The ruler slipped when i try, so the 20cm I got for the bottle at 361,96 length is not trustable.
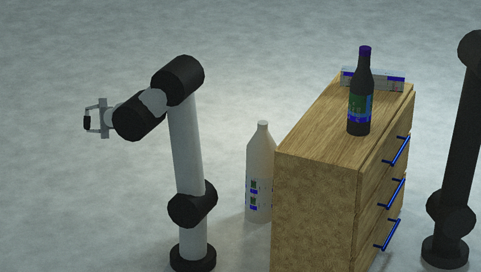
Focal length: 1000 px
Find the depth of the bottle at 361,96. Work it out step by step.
Actual span ≈ 23.7 cm
Edge pixels: (357, 136), (365, 45)
Span in pixels = √((365 − 357)² + (136 − 45)²) = 91 px
Distance from the camera = focal length × actual span / span in pixels = 1000 × 23.7 / 91 = 260.4 cm
